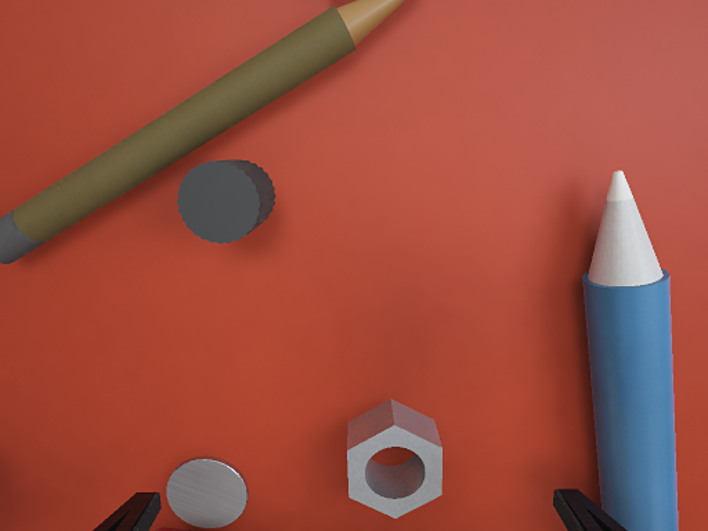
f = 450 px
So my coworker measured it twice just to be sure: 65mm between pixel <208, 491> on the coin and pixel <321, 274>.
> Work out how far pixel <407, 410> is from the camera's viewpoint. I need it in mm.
111mm.
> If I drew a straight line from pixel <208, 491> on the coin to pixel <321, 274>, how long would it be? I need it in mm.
65mm.
